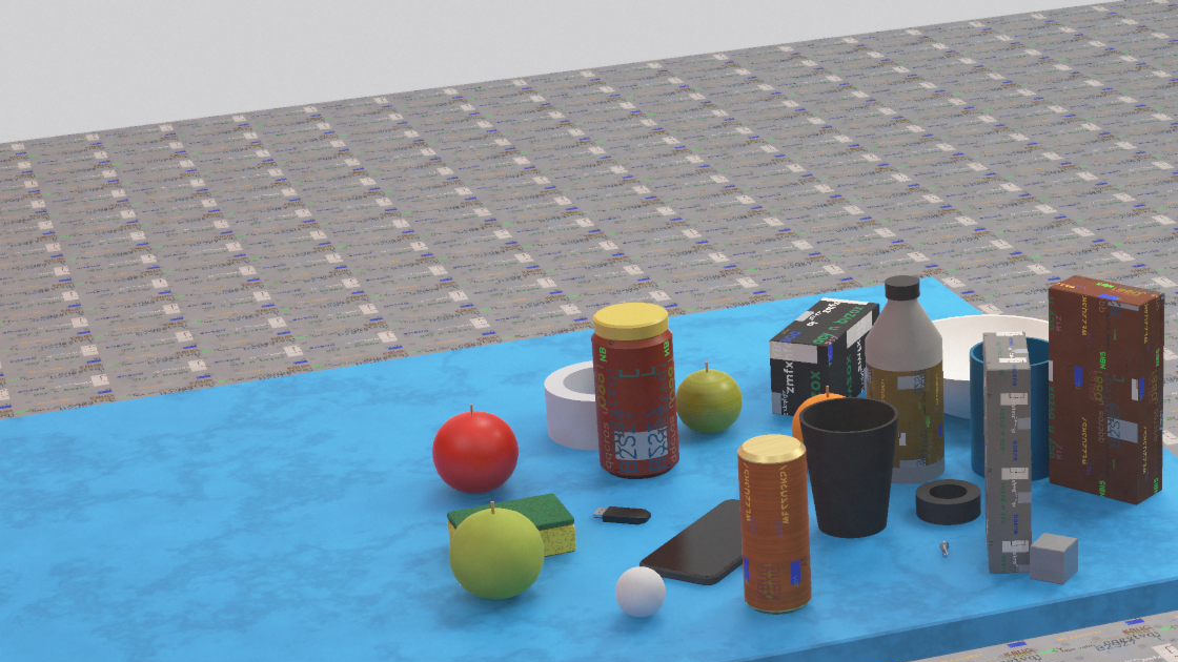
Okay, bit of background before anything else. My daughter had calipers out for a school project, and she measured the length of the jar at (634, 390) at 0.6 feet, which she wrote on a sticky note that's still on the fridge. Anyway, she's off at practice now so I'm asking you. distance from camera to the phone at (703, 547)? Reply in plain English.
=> Along the camera's viewing axis, the phone at (703, 547) is 8.7 feet out.
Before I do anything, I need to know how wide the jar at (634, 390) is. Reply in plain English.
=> For the jar at (634, 390), the width is 0.3 feet.
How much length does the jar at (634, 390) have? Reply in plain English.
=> The true length of the jar at (634, 390), not its pixel size, is 0.6 feet.
